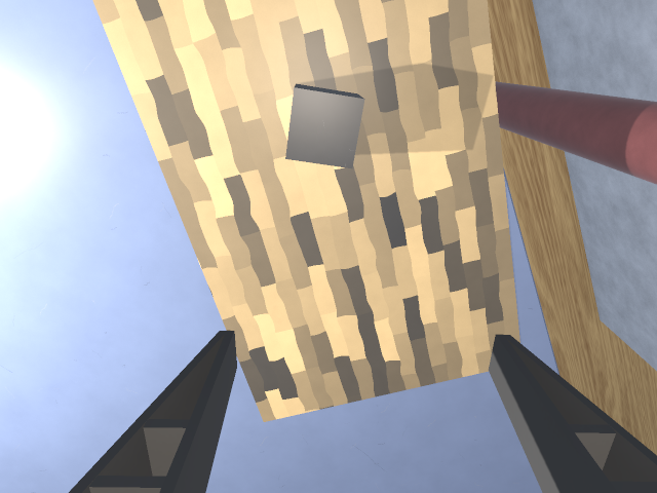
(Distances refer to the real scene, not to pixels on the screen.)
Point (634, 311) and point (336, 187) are 1.002 m apart.
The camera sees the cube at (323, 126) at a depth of 0.371 m.
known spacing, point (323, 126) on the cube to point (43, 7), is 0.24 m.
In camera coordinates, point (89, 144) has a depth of 0.393 m.
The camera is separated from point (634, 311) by 1.007 m.
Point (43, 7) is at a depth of 0.351 m.
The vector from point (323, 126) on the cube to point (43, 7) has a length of 0.24 m.
